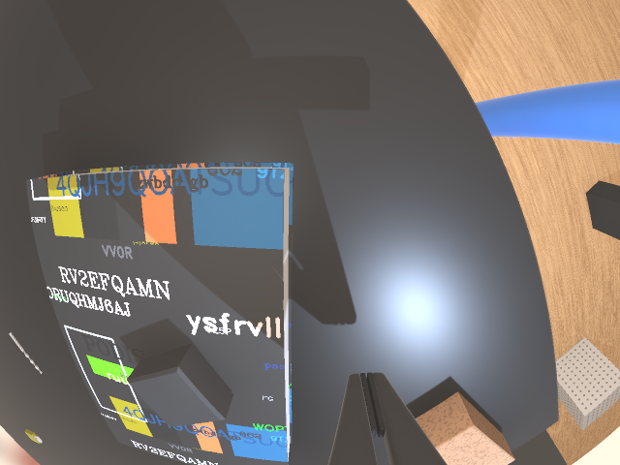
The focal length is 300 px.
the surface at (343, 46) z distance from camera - 11 centimeters.
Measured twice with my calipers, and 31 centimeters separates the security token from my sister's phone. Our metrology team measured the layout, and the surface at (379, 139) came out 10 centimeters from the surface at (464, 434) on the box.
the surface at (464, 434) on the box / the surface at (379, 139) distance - 10 centimeters.
